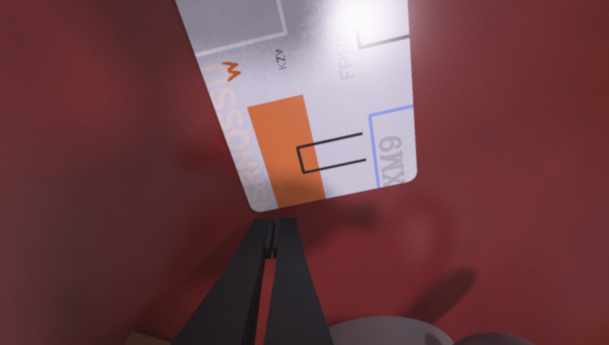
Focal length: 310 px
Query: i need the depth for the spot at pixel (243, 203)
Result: 10.1 cm.
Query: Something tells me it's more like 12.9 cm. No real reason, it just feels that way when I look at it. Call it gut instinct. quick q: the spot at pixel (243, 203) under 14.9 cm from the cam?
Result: Yes.
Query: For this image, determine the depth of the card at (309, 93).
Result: 8.5 cm.
